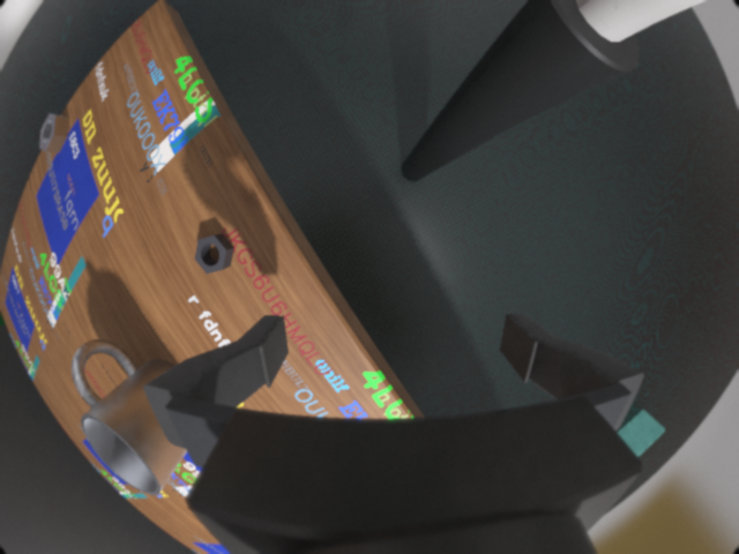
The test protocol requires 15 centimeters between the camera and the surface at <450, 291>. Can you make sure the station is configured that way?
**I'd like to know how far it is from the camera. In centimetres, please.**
108.1 centimeters

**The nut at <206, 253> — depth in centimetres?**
14.2 centimeters

